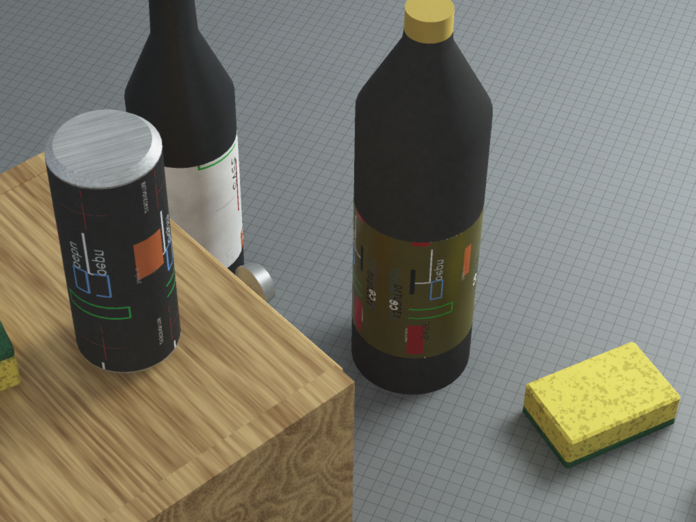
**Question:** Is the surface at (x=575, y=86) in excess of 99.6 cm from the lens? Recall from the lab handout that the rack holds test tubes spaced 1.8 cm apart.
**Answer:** Yes

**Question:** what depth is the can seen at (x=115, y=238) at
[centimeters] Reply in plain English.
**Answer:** The can seen at (x=115, y=238) has a depth from the camera of 71.3 cm.

